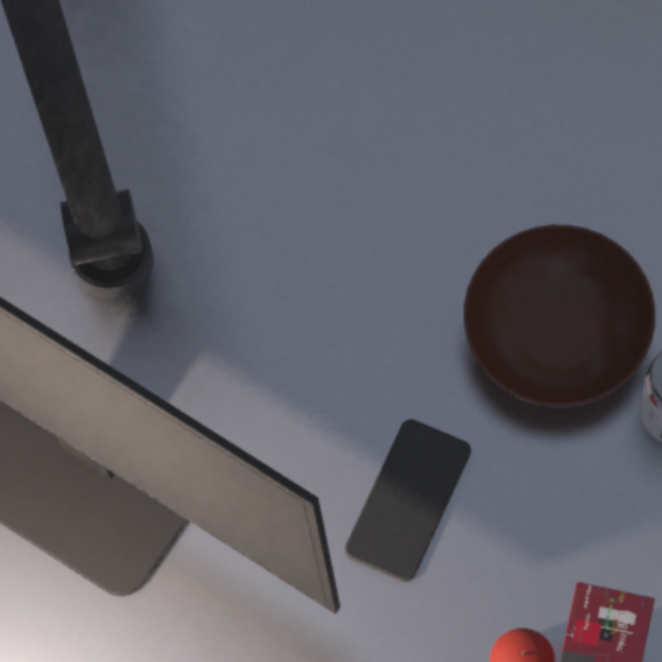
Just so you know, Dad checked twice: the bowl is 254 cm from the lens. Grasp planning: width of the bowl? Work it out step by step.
Depth ≈ 254.0 cm (as stated)
Endpoints: (494, 250), (625, 381)
Span in pixels = √((625 − 494)² + (381 − 250)²) = 185 px
Focal length ≈ 2680 px
Actual span = depth × span in pixels ÷ focal length = 254.0 × 185 ÷ 2680 = 17.5 cm
